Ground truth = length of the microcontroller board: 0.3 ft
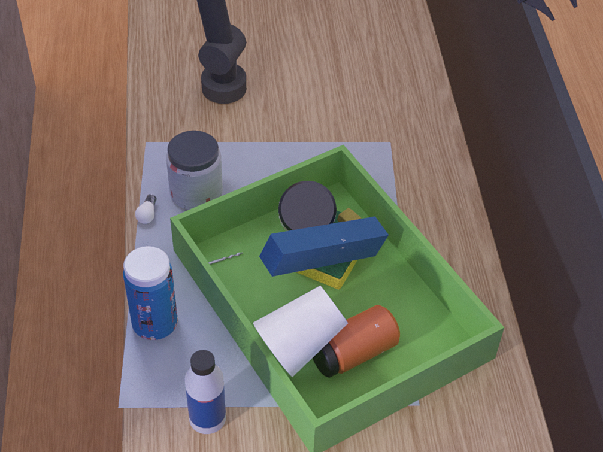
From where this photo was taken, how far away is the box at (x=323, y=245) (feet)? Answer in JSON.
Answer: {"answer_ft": 4.7}
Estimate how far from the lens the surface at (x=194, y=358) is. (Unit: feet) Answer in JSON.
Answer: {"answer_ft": 4.2}
